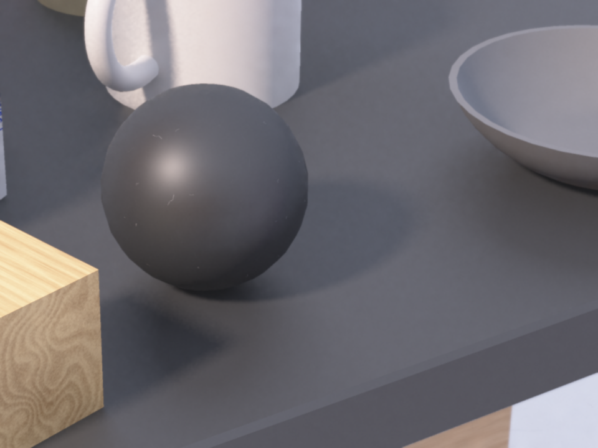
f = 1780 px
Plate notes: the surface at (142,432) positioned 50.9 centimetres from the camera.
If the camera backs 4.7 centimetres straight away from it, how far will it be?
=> That comes to 55.6 centimetres.
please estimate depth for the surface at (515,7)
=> It's 81 centimetres away.
